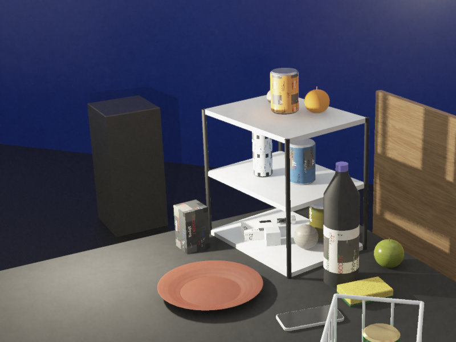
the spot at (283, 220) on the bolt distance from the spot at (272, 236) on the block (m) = 0.15
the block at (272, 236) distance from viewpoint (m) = 2.27
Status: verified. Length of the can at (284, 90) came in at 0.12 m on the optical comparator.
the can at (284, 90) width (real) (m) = 0.07
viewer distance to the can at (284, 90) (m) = 2.16
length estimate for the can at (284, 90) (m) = 0.12
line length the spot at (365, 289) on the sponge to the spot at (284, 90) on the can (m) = 0.55
